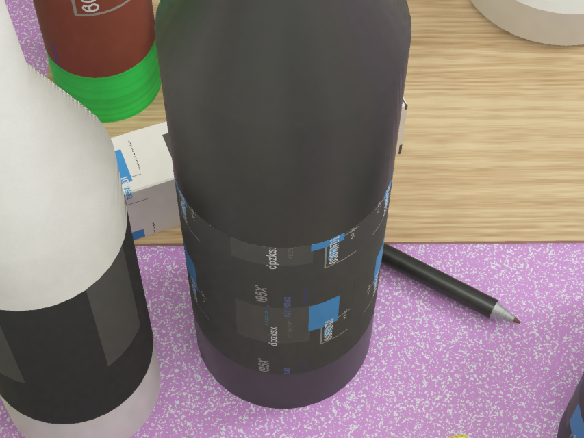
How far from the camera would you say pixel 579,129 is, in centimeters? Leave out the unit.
68.2
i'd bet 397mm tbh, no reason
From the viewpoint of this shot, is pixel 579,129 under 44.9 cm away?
no
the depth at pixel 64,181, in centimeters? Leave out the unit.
42
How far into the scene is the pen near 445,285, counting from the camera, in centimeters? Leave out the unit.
62
